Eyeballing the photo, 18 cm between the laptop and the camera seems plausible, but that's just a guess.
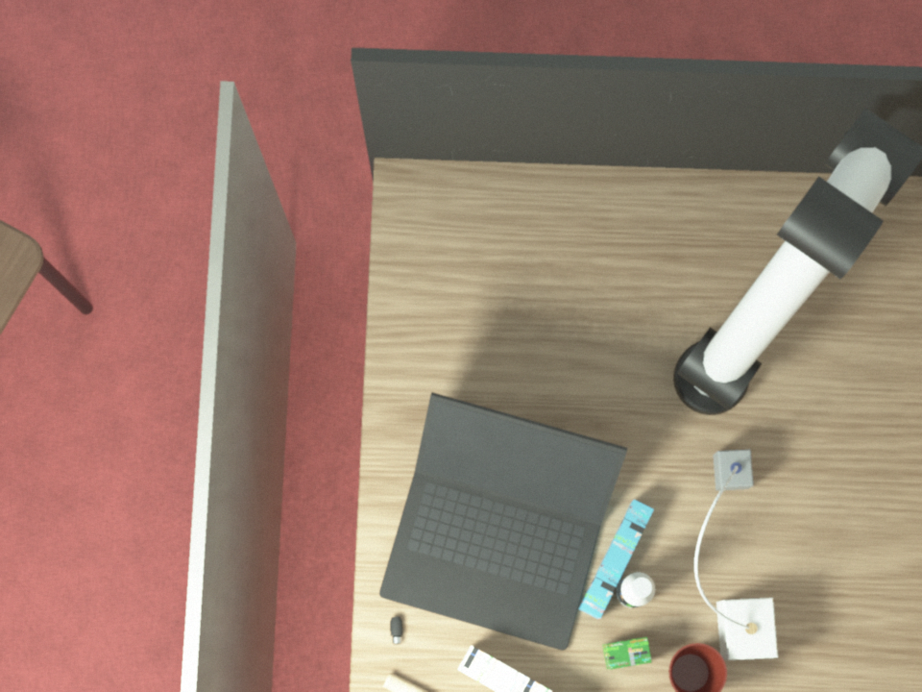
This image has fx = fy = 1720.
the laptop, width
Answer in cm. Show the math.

Depth ≈ 274.9 cm
Edges: (408, 495), (593, 548)
Size in the image = √((593 - 408)² + (548 - 495)²) = 192 px
Real size = depth × size in the image / focal length = 274.9 × 192 / 1720 = 30.7 cm
